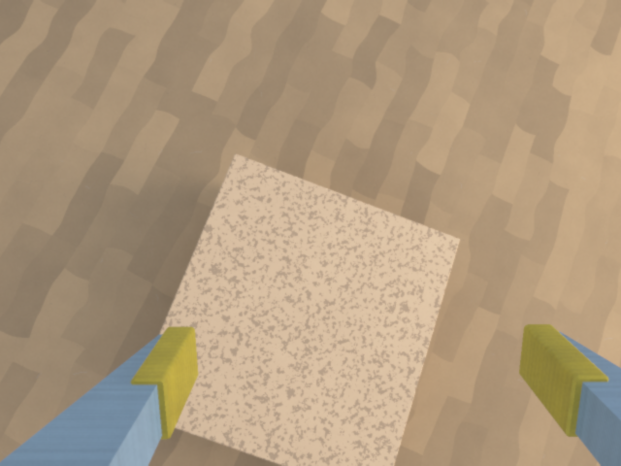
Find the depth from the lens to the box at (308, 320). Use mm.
335mm
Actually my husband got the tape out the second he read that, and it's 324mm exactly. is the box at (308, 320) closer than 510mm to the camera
Yes
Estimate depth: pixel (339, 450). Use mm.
310mm
